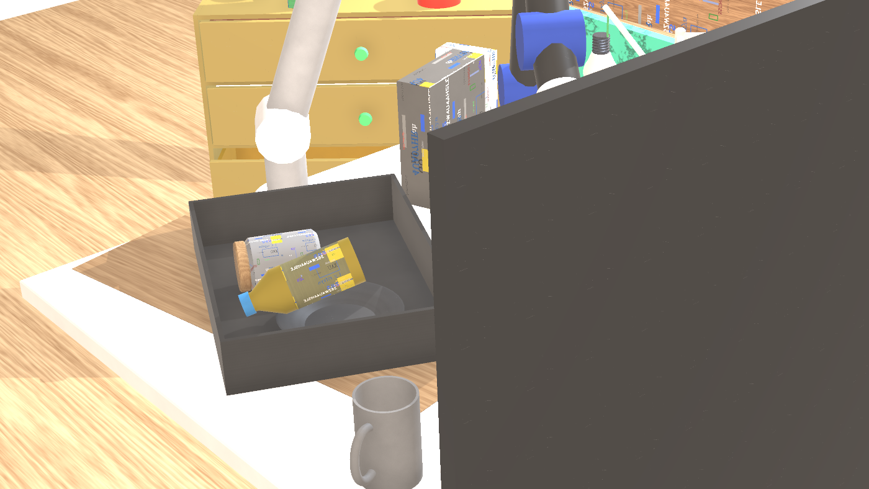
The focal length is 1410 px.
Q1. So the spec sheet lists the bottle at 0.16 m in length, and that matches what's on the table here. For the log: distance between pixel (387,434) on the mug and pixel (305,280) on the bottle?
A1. It comes to 0.37 m.

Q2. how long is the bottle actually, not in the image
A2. It's 0.16 m, as stated.

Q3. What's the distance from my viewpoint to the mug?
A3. The camera is 1.49 m from the mug.

